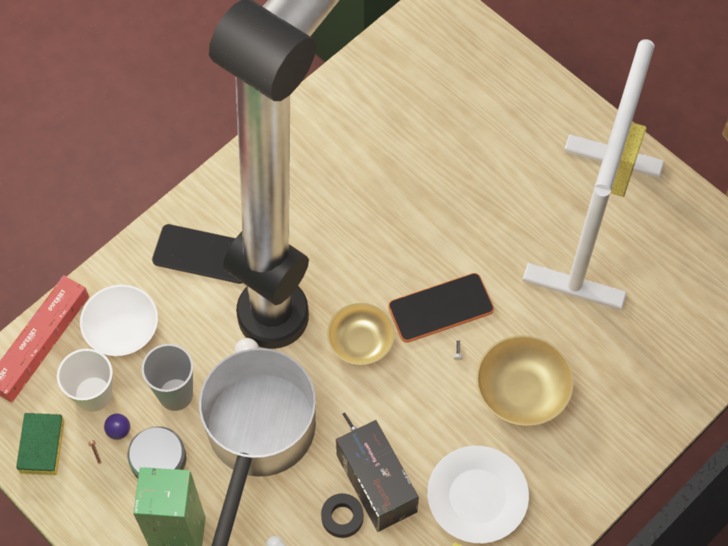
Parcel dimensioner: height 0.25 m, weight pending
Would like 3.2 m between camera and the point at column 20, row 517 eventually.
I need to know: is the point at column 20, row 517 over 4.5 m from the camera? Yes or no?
no
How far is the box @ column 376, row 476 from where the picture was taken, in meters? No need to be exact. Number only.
2.2
